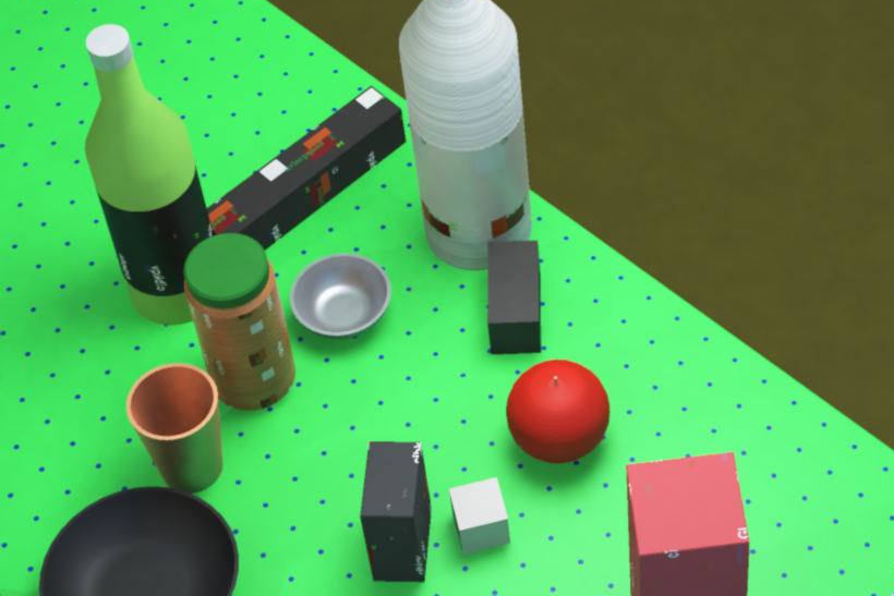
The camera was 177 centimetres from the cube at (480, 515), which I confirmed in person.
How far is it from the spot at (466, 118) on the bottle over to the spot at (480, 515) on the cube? Straight-line distance, the spot at (466, 118) on the bottle to the spot at (480, 515) on the cube: 29 centimetres.
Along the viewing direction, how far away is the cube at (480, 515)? The z-distance from the camera to the cube at (480, 515) is 177 centimetres.
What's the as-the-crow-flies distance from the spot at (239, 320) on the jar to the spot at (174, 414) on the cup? A straight line from the spot at (239, 320) on the jar to the spot at (174, 414) on the cup would be 11 centimetres long.
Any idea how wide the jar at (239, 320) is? The jar at (239, 320) measures 6 centimetres across.
